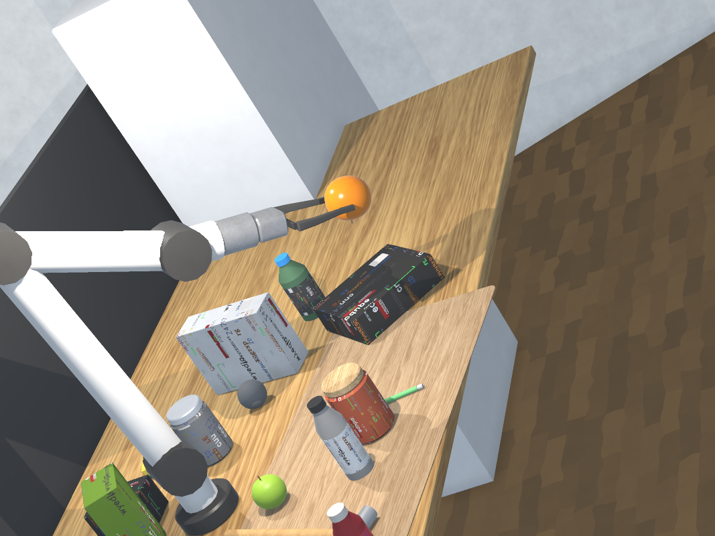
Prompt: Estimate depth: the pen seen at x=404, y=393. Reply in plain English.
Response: 2.86 meters, roughly.

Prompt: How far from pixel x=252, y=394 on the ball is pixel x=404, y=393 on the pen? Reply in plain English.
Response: I get 0.36 meters.

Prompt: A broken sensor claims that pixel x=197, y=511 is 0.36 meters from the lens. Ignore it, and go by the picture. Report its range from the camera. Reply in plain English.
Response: That's 2.85 meters.

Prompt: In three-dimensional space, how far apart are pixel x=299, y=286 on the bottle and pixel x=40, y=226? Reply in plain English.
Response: Roughly 0.59 meters in a straight line.

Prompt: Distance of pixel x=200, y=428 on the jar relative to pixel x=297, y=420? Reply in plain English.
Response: Somewhere around 0.18 meters.

